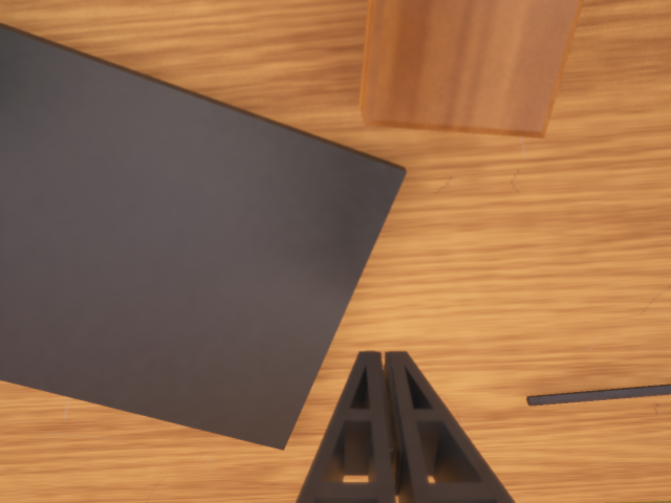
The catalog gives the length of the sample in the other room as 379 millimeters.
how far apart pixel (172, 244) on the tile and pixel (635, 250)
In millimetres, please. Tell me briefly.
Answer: Pixel (172, 244) on the tile and pixel (635, 250) are 125 millimeters apart.
